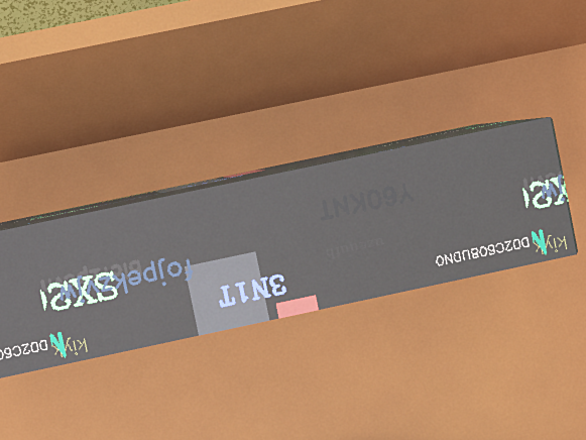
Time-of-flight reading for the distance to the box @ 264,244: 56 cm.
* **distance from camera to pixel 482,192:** 56.9 cm
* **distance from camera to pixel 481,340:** 66.4 cm
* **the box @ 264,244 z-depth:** 56 cm
